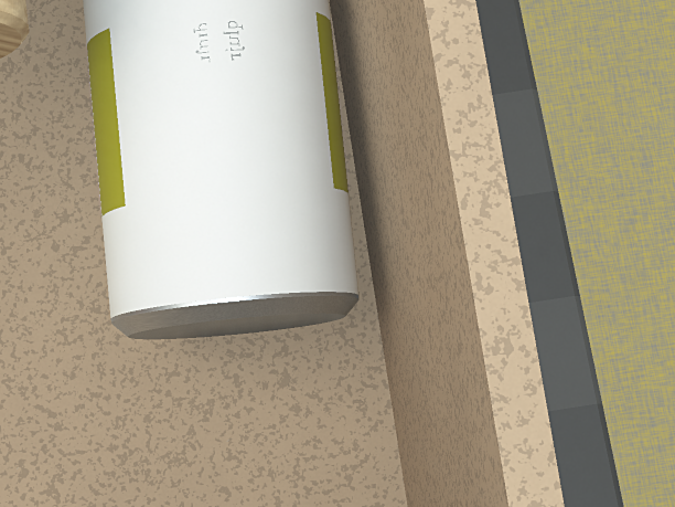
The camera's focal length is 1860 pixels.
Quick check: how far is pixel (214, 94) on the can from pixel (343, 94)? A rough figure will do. 9 centimetres
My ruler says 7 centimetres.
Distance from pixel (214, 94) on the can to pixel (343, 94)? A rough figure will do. 7 centimetres
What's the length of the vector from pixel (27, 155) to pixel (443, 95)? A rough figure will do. 16 centimetres
